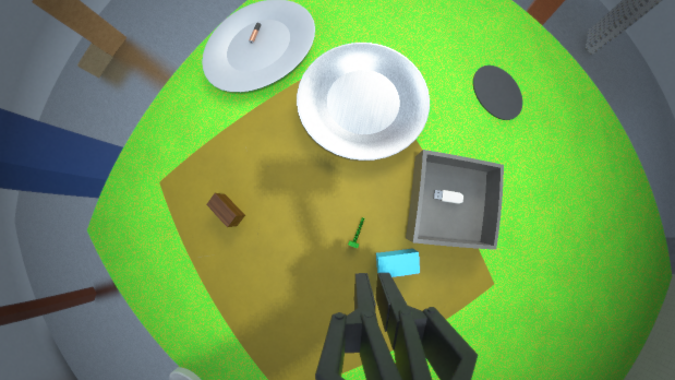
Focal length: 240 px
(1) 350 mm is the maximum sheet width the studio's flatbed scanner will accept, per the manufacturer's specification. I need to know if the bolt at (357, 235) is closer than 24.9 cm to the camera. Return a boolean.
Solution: false
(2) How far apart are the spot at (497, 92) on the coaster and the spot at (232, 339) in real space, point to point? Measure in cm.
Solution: 60.6 cm
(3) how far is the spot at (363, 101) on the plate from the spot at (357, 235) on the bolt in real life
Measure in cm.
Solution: 19.1 cm
